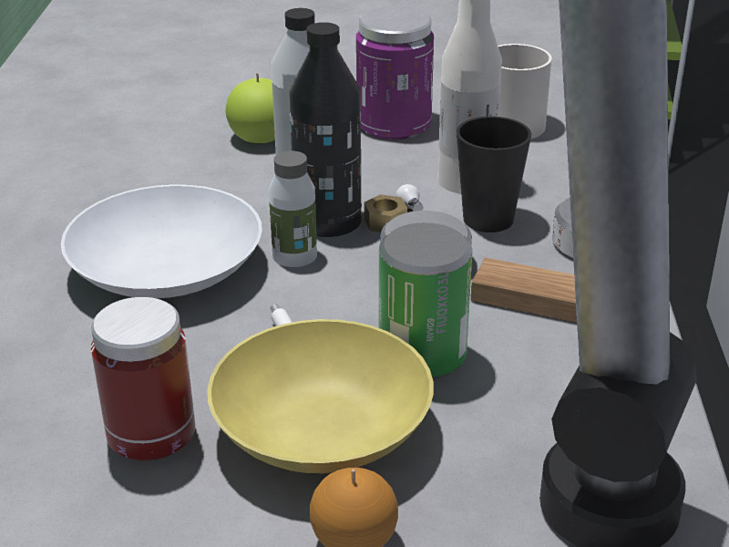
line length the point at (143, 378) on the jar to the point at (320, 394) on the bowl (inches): 6.4
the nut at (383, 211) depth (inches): 45.1
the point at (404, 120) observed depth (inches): 50.1
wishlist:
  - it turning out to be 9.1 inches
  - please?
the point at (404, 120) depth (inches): 50.1
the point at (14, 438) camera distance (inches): 34.4
